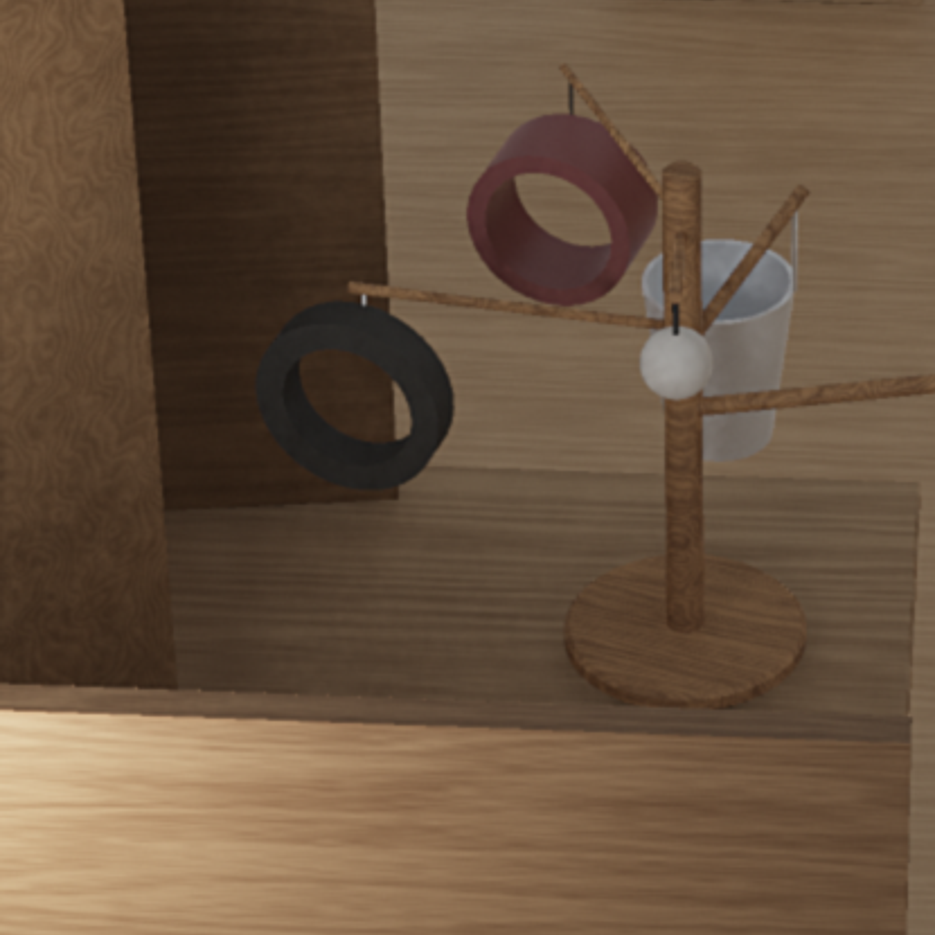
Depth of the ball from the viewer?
Looks like 2.82 m.
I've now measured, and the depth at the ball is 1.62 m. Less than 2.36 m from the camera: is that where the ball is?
Yep.
